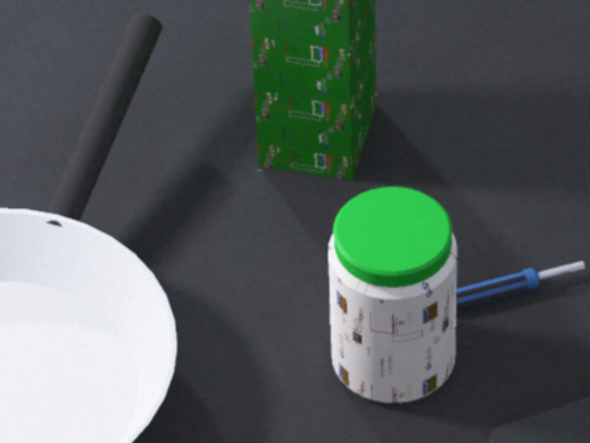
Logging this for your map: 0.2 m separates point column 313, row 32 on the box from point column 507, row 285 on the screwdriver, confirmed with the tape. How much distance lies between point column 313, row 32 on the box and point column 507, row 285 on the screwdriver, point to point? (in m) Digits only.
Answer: 0.2
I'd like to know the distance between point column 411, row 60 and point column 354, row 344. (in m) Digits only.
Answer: 0.3
